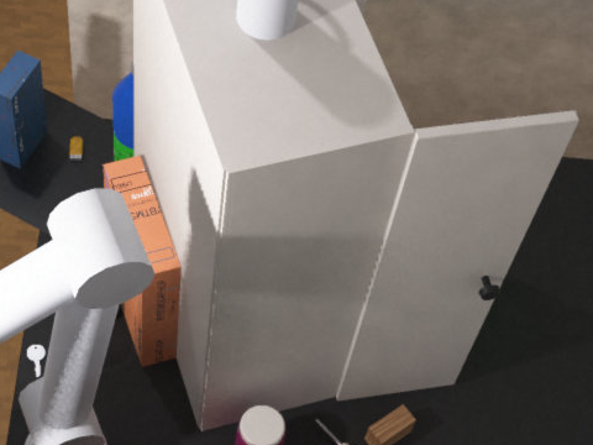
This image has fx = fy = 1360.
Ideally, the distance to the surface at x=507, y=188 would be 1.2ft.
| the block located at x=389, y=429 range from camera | 6.6ft. |
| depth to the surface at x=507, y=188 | 5.3ft. |
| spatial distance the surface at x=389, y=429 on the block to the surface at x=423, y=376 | 0.3ft. |
